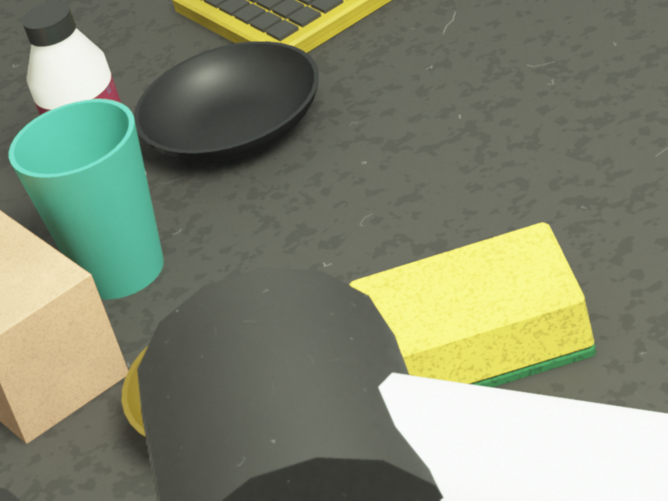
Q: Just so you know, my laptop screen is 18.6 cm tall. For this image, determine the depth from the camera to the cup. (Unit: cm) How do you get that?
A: Physical size ≈ 6.4 cm
Edges: (38, 212), (148, 189)
Apparent size = √((148 − 38)² + (212 − 189)²) = 112 px
Focal length ≈ 2150 px
Depth = focal length × physical size / apparent size = 2150 × 6.4 / 112 = 122.9 cm
